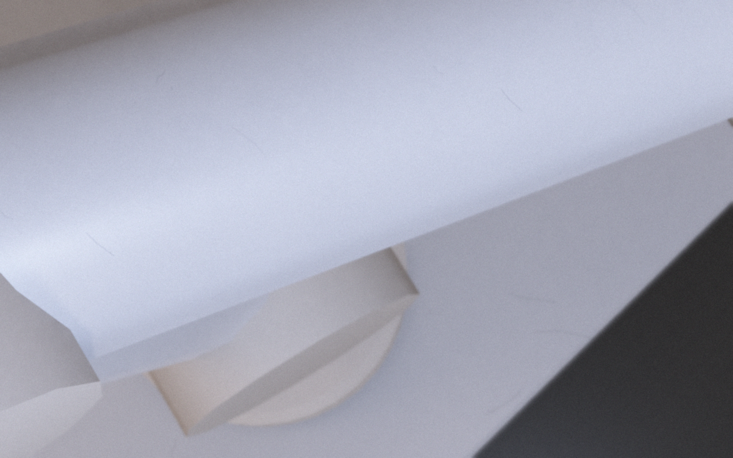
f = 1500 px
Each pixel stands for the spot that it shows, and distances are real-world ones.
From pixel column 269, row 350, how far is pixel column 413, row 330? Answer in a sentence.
They're about 15.4 cm apart.
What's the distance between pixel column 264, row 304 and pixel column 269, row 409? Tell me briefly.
Around 11.6 cm, point to point.
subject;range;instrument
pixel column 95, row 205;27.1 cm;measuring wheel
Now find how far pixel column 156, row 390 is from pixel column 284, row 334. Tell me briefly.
Straight line: 16.7 cm.
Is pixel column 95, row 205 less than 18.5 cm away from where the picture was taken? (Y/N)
N
